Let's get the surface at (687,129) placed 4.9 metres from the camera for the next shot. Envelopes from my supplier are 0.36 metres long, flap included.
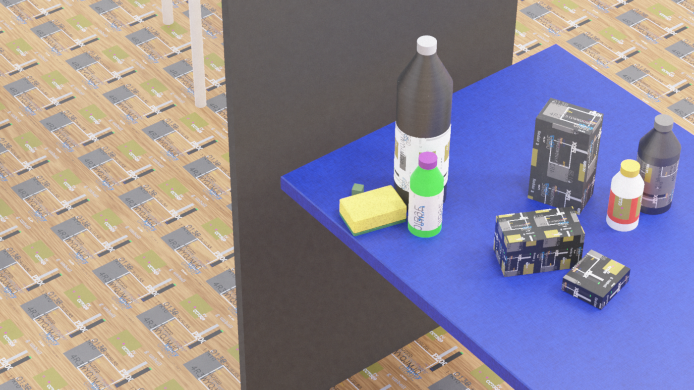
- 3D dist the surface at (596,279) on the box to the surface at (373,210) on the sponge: 0.4 metres
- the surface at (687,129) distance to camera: 4.1 metres
